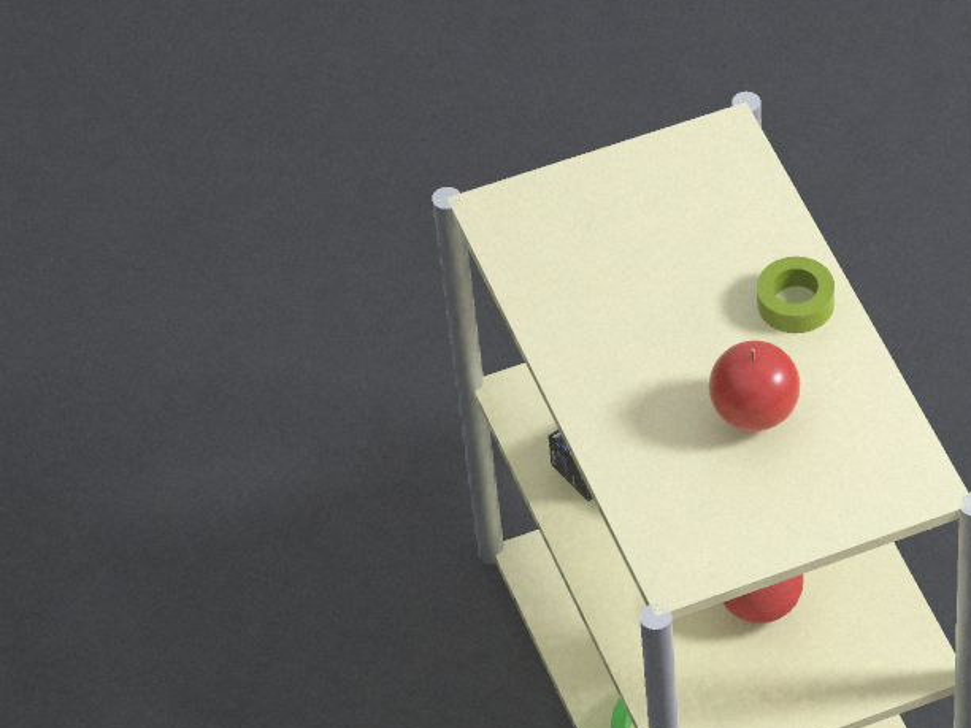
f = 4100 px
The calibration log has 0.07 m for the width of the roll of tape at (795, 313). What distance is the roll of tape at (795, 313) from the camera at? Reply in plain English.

The roll of tape at (795, 313) has a depth from the camera of 3.76 m.

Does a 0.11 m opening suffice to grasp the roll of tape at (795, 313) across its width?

Yes.

